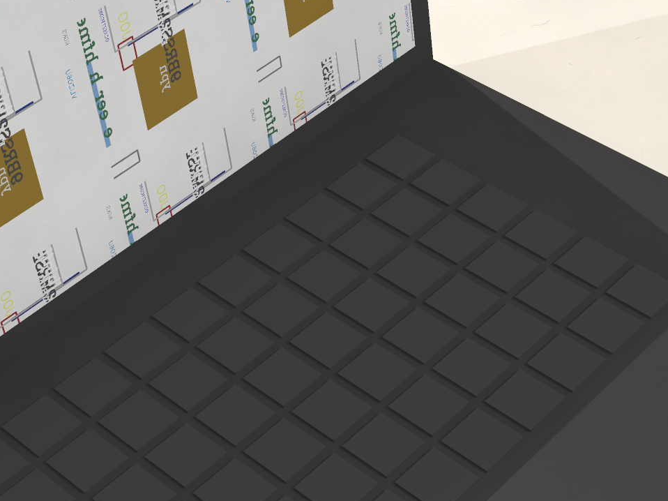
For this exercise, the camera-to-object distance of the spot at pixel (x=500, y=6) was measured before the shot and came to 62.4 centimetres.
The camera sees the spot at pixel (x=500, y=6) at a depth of 62.4 centimetres.
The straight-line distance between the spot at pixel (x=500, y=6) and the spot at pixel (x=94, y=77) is 20.8 centimetres.
